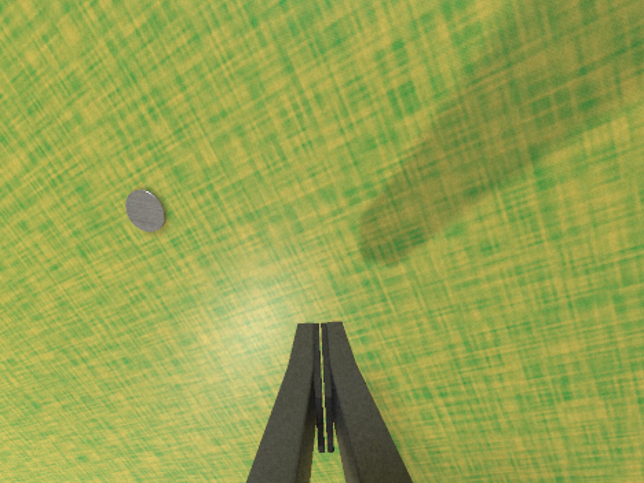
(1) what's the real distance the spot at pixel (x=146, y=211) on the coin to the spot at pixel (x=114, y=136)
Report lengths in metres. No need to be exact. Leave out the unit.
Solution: 0.04
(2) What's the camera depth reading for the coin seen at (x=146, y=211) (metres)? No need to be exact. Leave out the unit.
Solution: 0.15
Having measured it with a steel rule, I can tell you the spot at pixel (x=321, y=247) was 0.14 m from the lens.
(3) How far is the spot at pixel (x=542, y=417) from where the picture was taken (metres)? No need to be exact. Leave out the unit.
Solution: 0.15
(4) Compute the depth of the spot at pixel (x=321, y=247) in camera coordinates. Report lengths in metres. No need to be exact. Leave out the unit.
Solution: 0.14
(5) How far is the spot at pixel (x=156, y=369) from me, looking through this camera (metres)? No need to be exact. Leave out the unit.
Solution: 0.19
